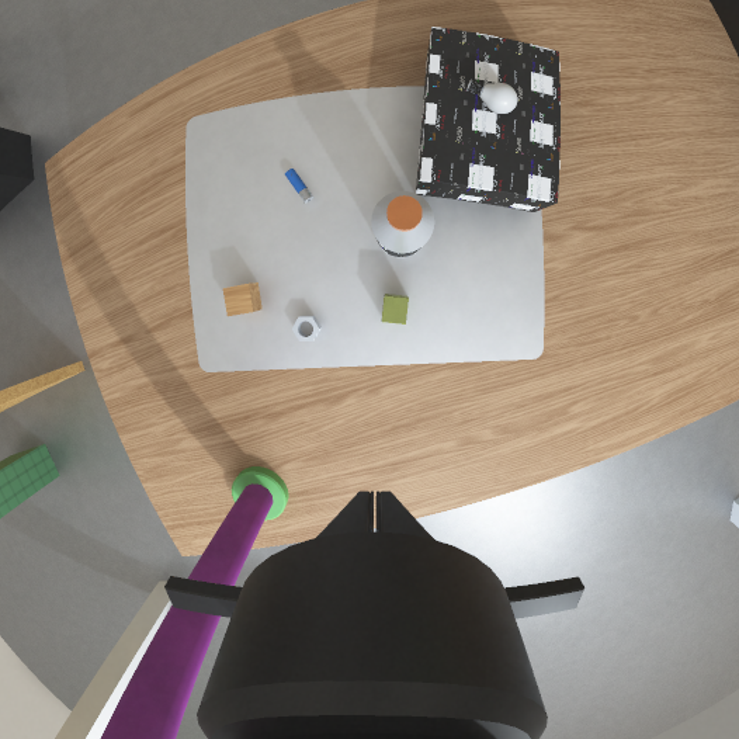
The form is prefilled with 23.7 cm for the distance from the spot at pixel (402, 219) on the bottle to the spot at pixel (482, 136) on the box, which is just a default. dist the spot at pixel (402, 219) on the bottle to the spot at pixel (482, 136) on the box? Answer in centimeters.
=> 18
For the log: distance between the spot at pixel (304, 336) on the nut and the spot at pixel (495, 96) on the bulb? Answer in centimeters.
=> 37.6
